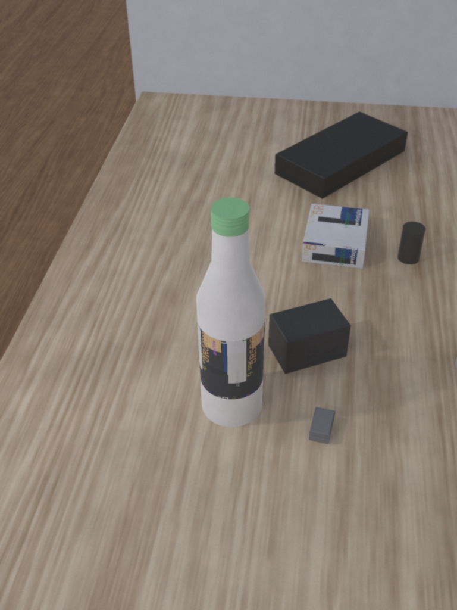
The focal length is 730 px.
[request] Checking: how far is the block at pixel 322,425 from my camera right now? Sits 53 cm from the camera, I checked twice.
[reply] 53 cm
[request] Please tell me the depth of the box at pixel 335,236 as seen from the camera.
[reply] 68.6 cm
